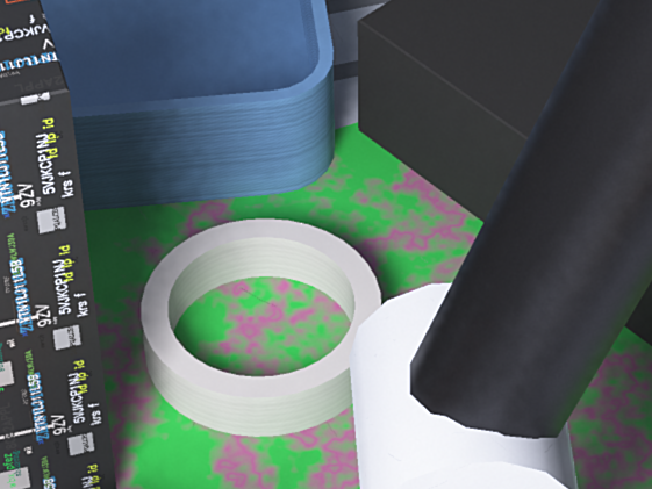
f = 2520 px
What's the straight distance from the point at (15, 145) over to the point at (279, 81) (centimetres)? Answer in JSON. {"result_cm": 31.5}
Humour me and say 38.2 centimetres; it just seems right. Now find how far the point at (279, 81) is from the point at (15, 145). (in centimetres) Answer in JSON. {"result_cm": 31.5}
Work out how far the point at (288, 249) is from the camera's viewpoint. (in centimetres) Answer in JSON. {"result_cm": 105}
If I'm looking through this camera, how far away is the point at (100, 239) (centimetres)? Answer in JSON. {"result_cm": 108}
